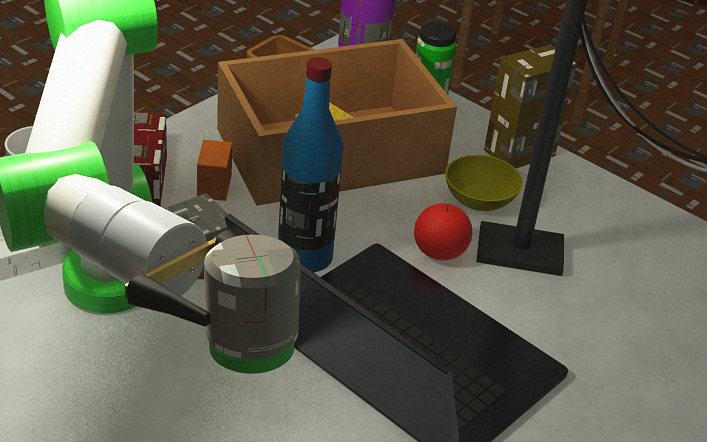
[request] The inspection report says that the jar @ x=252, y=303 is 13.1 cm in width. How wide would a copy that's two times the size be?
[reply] That comes to 26.2 cm.
